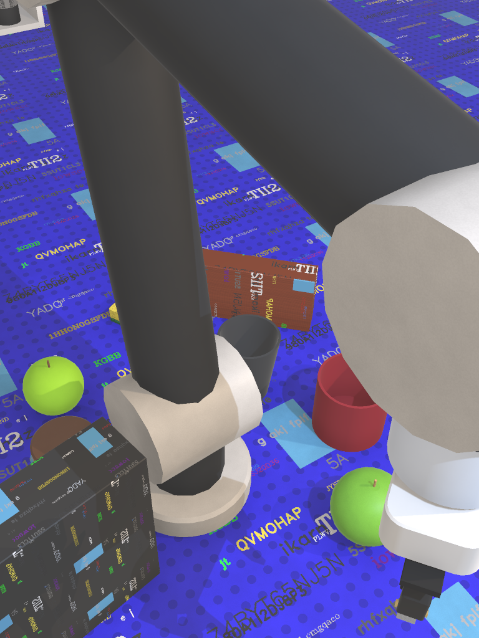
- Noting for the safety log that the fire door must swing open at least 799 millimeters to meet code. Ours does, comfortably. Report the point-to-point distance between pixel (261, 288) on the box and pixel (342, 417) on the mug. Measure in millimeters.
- 230 millimeters.
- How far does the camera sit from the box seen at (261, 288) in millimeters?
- 955 millimeters.
